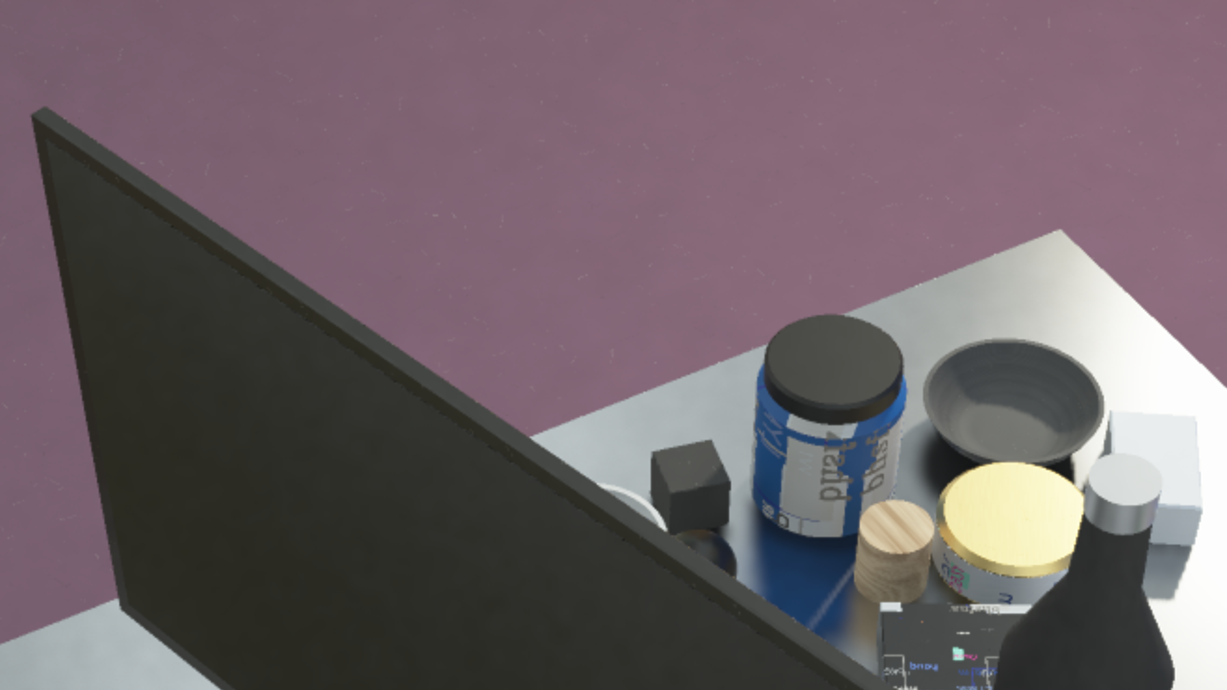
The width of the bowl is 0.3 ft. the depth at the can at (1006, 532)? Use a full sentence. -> The z-distance from the camera to the can at (1006, 532) is 4.4 ft.
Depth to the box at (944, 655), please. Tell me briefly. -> The depth of the box at (944, 655) is 4.3 ft.
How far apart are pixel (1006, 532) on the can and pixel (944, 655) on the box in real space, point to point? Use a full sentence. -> As the crow flies, pixel (1006, 532) on the can to pixel (944, 655) on the box is 0.3 ft.
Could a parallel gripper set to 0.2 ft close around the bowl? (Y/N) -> N
